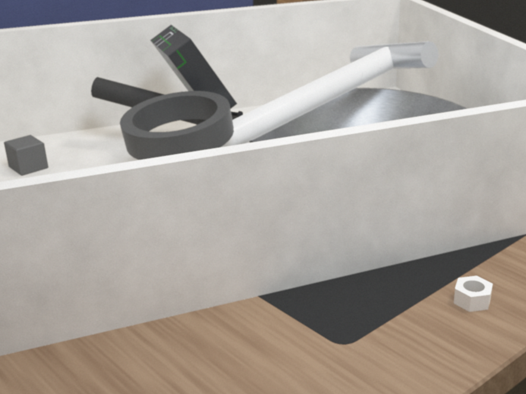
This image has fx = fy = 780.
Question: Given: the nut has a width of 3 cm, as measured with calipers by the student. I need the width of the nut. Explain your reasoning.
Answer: Physical size ≈ 3.0 cm (your figure)
So the width is 3.0 cm.
